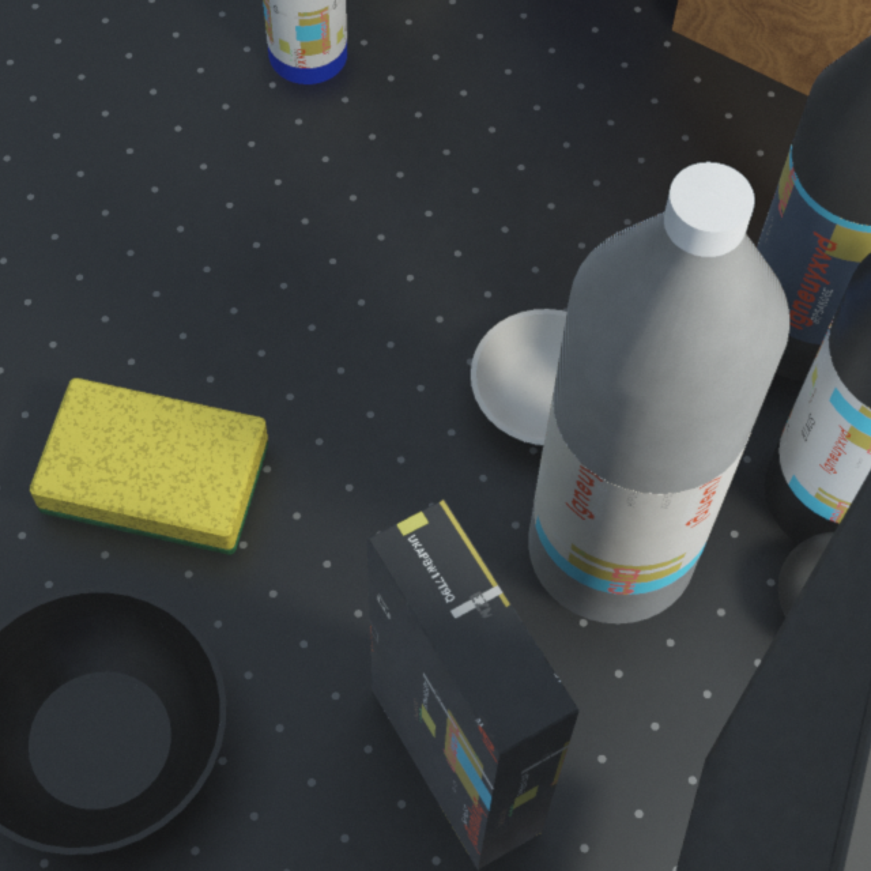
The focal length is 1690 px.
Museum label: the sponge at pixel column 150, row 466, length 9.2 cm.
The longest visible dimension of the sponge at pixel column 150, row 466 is 9.2 cm.
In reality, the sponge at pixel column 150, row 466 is 6.1 cm wide.
